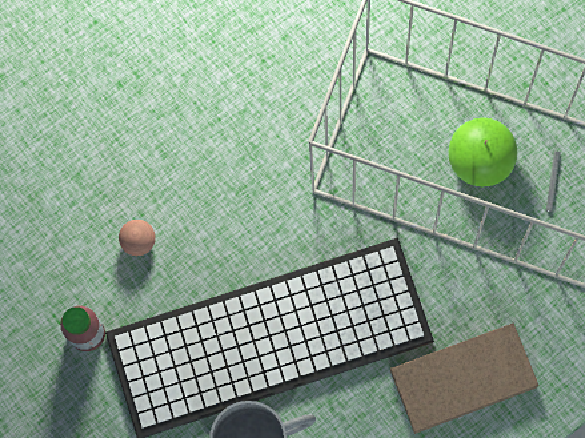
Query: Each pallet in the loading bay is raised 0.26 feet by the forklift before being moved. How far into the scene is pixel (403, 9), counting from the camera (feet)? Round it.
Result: It's 7 feet away.
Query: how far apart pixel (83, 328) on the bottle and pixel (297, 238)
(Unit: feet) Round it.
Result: Looks like 1 foot.
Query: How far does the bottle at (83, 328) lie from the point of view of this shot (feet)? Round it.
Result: Close to 6 feet.
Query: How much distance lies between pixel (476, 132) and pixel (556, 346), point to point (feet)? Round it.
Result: Around 1 foot.
